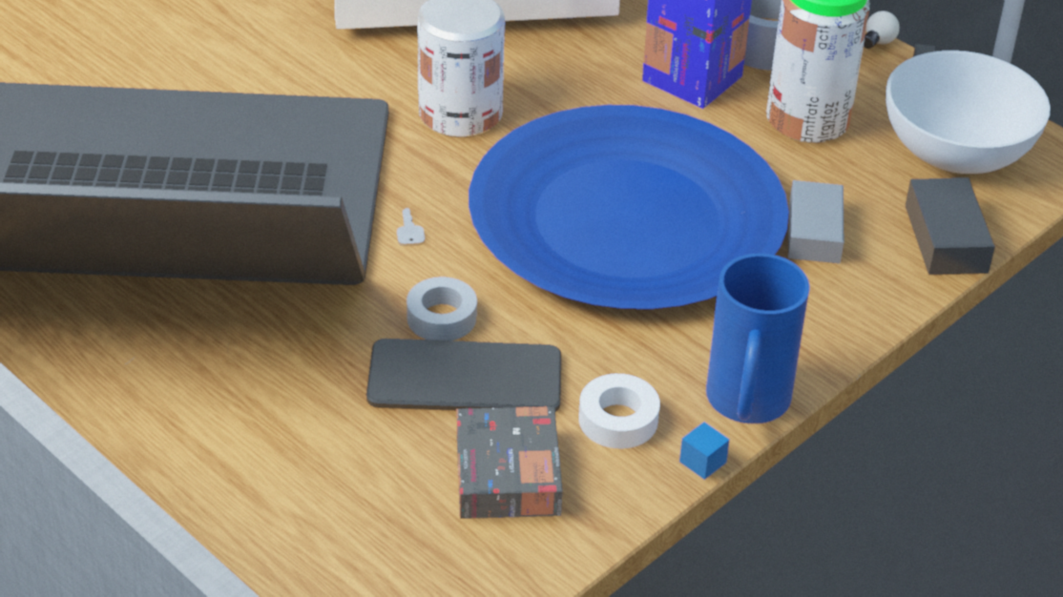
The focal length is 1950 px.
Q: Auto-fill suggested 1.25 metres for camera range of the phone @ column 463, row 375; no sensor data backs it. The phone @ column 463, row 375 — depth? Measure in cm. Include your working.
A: Real size ≈ 14.5 cm
Edge pixels: (369, 372), (561, 379)
Apparent size = √((561 - 369)² + (379 - 372)²) = 192 px
Depth = focal length × real size / apparent size = 1950 × 14.5 / 192 = 147.3 cm
